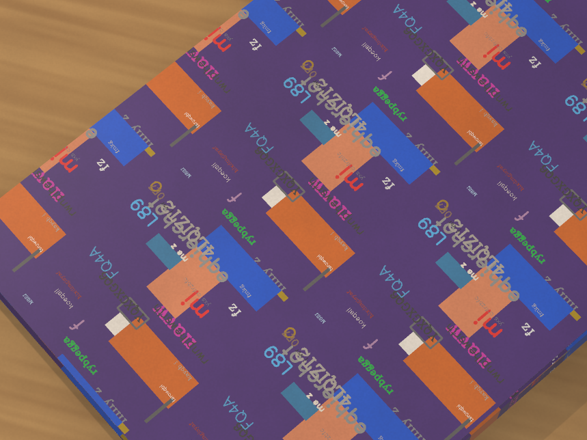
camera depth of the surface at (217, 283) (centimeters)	71
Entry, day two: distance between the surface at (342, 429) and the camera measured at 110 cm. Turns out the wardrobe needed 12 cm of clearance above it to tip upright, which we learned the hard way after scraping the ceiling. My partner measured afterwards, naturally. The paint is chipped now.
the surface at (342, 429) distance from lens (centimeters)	110
